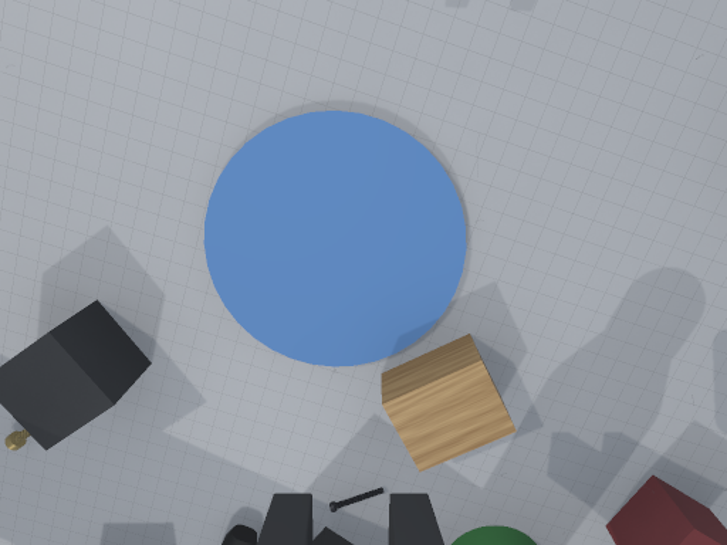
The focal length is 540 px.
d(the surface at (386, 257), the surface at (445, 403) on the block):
6 centimeters
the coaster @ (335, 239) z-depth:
21 centimeters
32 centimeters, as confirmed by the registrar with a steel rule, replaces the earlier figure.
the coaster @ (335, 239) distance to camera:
32 centimeters
